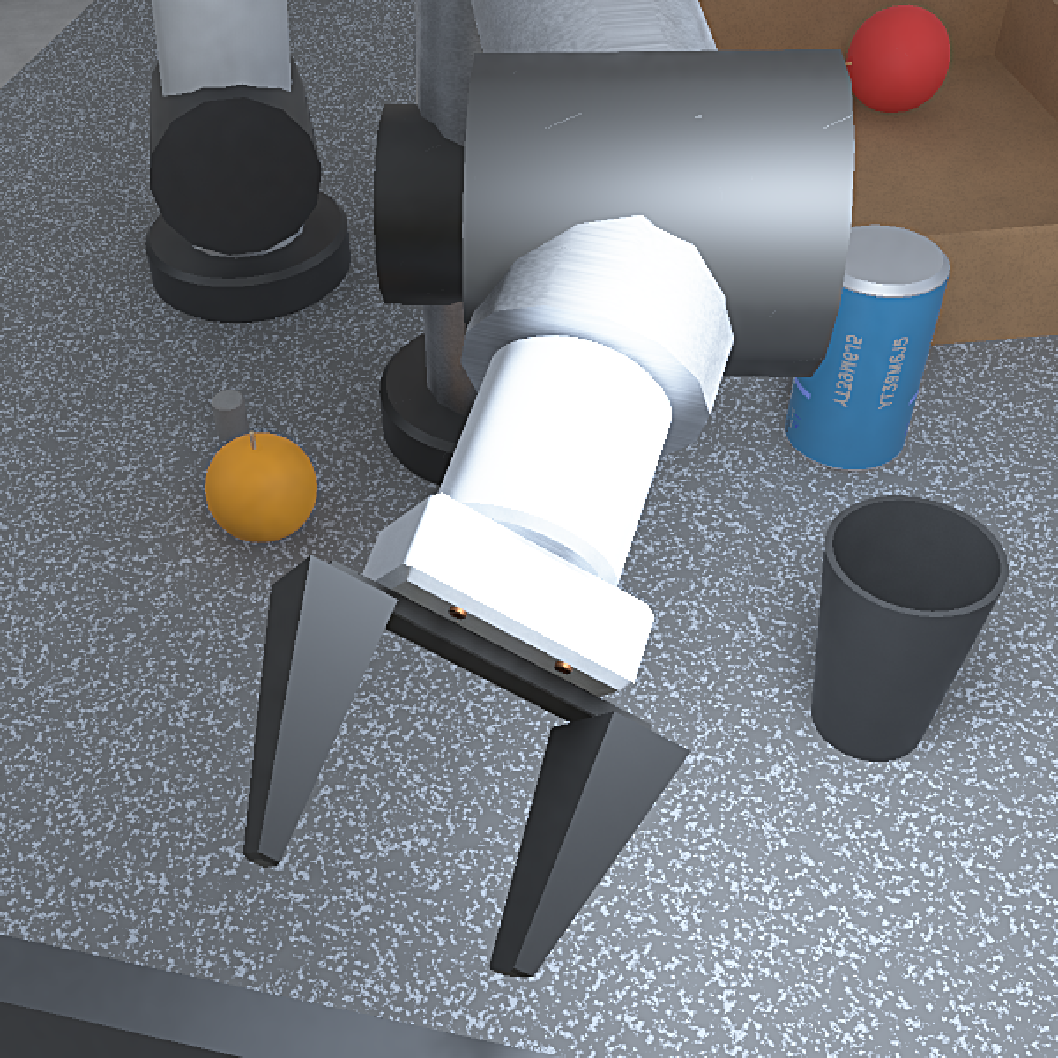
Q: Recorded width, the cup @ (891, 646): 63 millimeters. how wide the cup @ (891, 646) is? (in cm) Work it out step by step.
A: Actual size ~ 6.3 cm (given)
There's nothing to calculate: the width is 6.3 cm.
